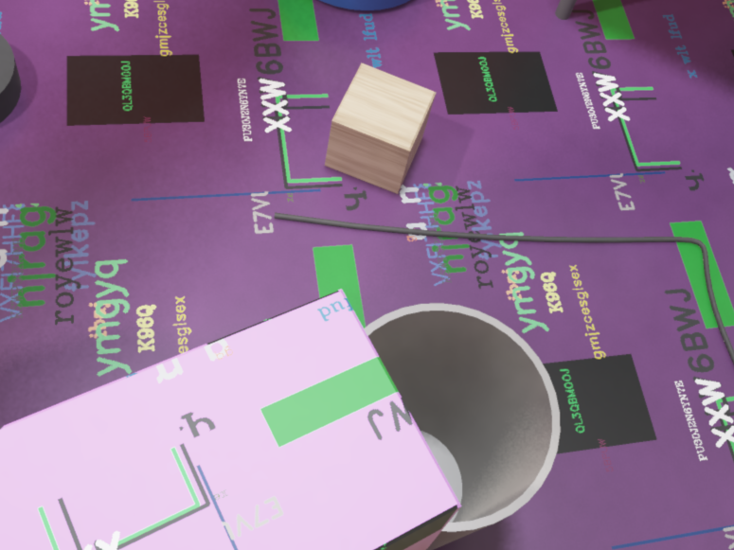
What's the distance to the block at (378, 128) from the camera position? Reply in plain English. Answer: 47.5cm, roughly.
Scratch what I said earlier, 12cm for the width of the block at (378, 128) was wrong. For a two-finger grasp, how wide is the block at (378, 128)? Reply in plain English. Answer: I'd say 4.4cm.
